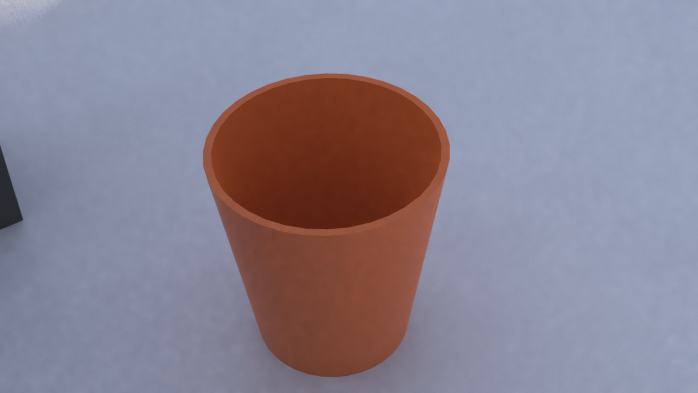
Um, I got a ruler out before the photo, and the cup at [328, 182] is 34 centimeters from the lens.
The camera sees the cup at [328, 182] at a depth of 34 centimeters.
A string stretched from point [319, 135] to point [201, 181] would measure 7.5 centimeters.
